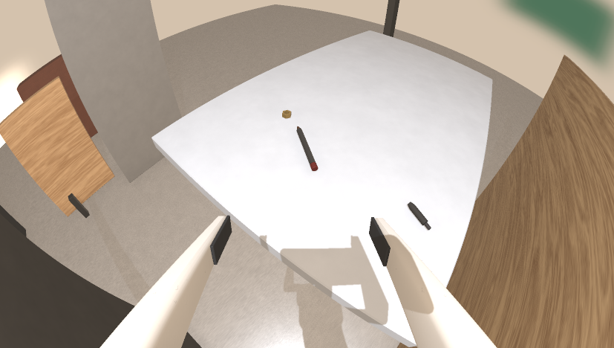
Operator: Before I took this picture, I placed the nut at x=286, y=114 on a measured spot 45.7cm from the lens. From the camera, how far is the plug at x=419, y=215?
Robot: 31.4cm
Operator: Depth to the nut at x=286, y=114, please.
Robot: 45.7cm
